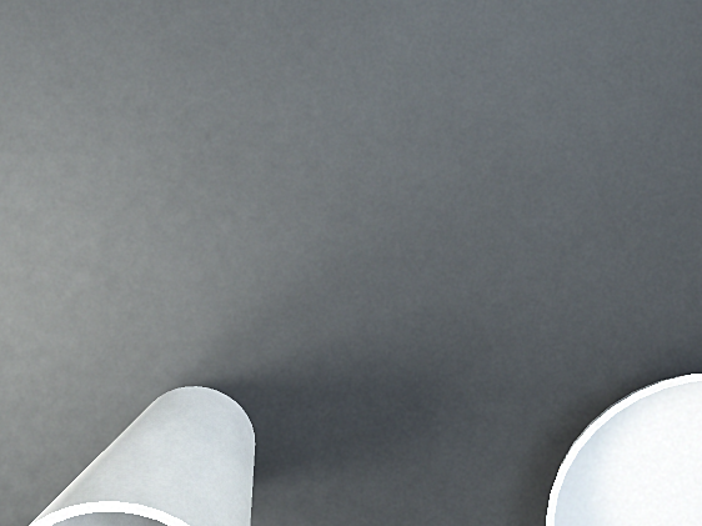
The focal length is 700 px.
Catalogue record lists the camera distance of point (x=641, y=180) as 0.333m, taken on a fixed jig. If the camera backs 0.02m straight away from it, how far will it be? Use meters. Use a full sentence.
That would be 0.353m.

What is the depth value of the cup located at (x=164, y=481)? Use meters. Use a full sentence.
The distance between the lens and the cup located at (x=164, y=481) is 0.25m.

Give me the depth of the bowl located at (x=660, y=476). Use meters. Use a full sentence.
The bowl located at (x=660, y=476) has a depth from the camera of 0.362m.

